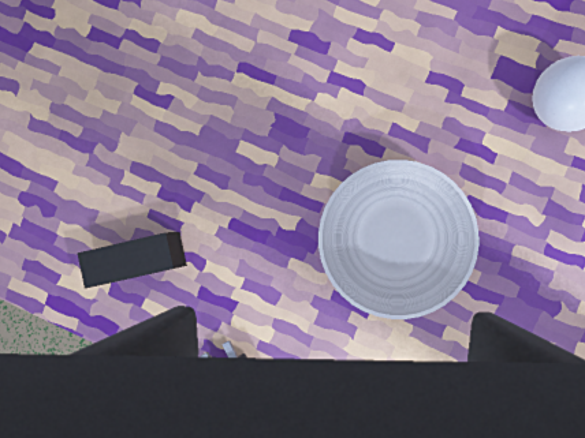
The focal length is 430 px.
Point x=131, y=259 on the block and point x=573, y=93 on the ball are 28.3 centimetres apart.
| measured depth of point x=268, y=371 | 4.9 centimetres |
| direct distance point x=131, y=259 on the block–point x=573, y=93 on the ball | 28.3 centimetres |
